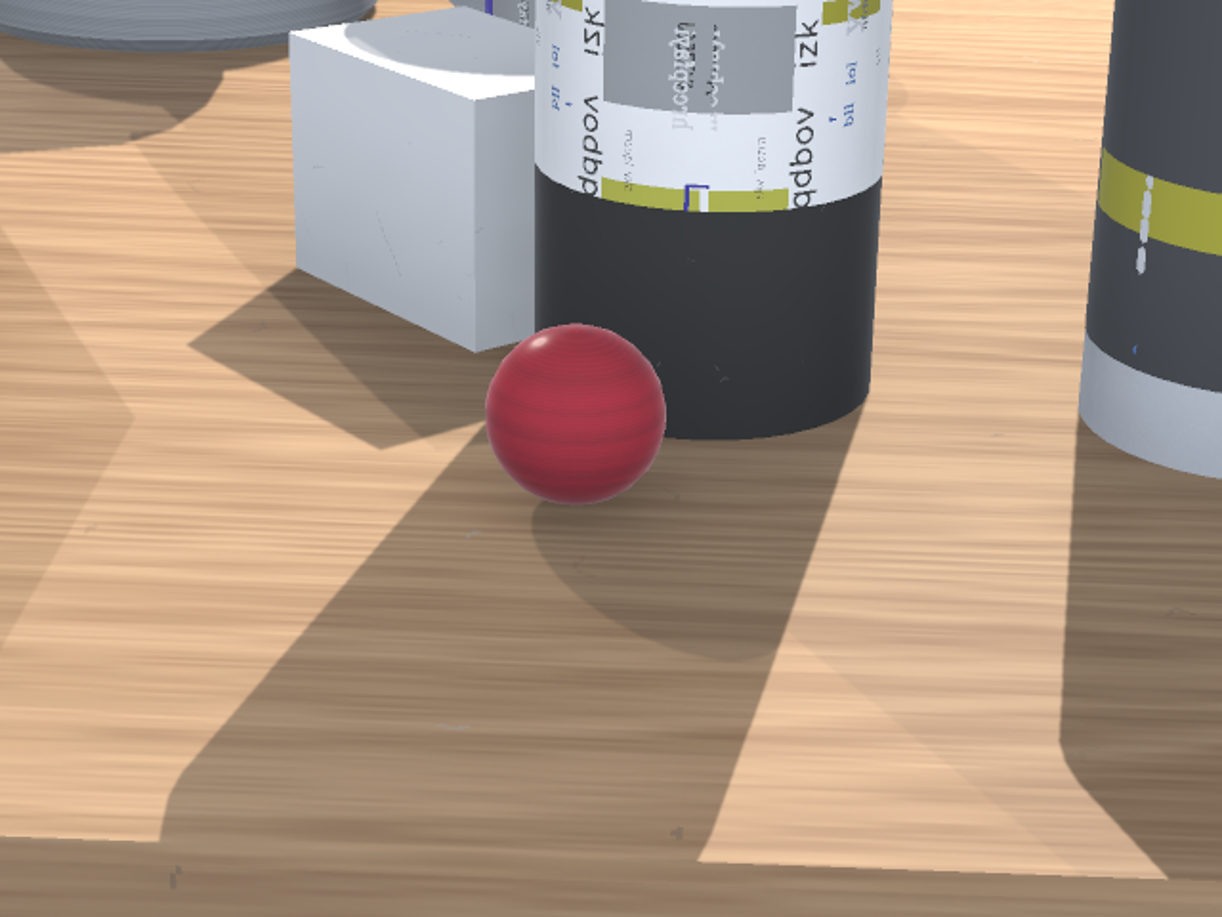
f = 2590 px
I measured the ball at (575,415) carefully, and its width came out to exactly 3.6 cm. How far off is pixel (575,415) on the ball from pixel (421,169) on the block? Approx. 12.5 cm
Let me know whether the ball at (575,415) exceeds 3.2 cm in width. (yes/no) Yes
